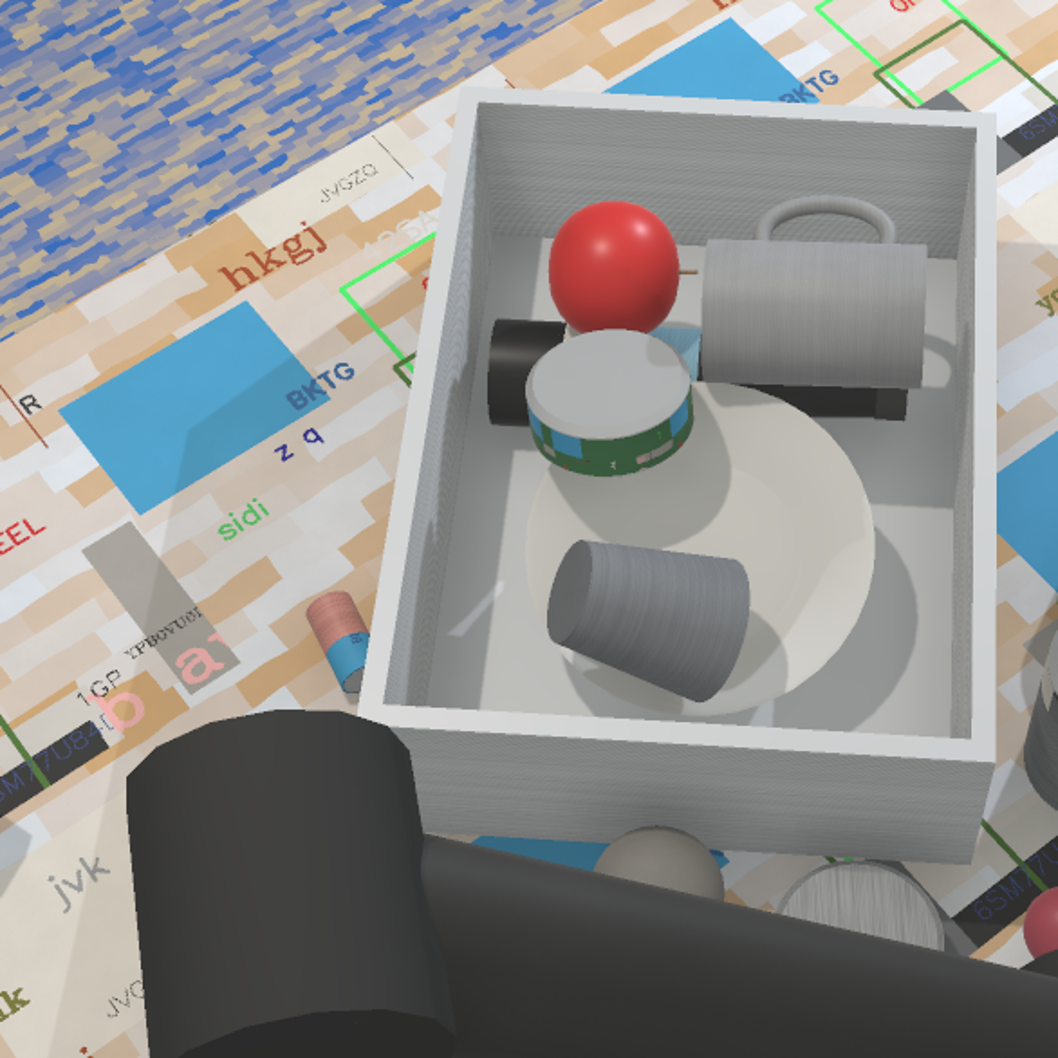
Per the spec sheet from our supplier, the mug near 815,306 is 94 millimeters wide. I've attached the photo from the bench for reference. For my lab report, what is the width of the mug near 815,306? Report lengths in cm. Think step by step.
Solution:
Physical size: about 9.4 cm (from the question)
There's nothing to calculate: the width is 9.4 cm.
